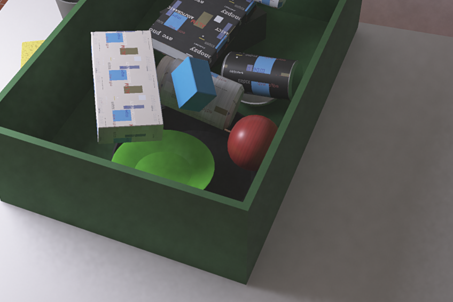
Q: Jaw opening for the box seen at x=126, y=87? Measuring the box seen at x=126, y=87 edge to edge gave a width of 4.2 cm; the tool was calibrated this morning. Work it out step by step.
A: Physical size ≈ 4.2 cm (as stated)
There's nothing to calculate: the width is 4.2 cm.
